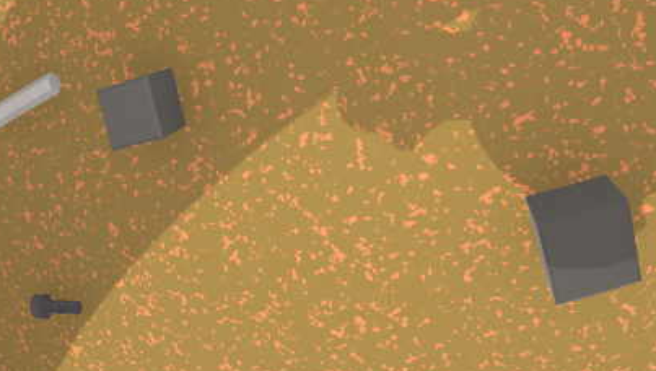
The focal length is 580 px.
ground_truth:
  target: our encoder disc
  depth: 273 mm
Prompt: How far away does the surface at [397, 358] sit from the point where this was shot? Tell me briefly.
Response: 222 mm from the camera.

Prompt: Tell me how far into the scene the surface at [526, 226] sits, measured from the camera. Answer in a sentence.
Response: That's 195 mm.

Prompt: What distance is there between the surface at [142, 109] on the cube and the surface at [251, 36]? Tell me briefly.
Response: Approximately 44 mm.

